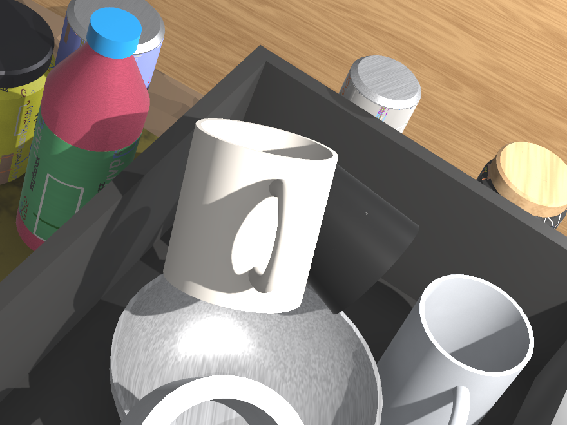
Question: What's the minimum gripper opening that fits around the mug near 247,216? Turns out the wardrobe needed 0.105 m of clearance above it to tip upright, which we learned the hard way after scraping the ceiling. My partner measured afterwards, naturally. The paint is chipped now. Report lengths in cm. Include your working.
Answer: Distance from the camera ≈ 64.2 cm
Edge pixels: (178, 199), (318, 234)
Span in the image = √((318 - 178)² + (234 - 199)²) = 144 px
Focal length ≈ 1150 px
True span = distance from the camera × span in the image / focal length = 64.2 × 144 / 1150 = 8.0 cm
